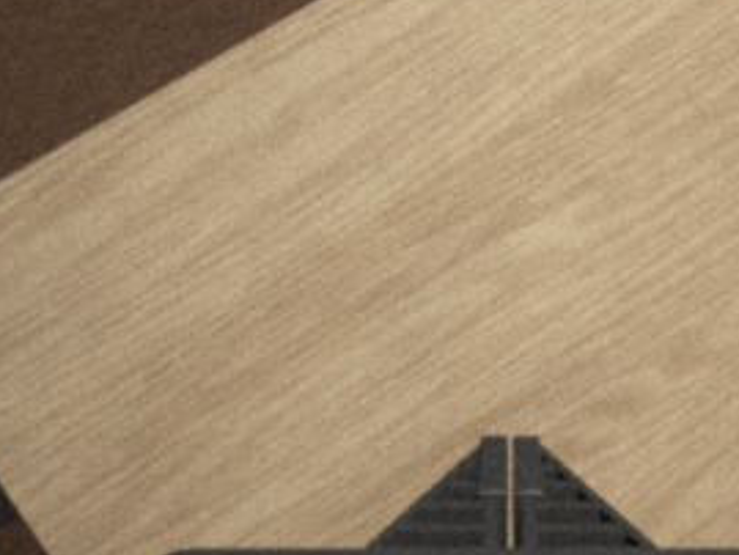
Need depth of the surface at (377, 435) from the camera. Estimated at 16.2 inches.
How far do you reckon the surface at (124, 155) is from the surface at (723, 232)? About 13.4 inches, straight-line.
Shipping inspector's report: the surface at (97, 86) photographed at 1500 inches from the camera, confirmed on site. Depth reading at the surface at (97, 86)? Roughly 44.6 inches. The 1500 inches figure must have the wrong number or unit.
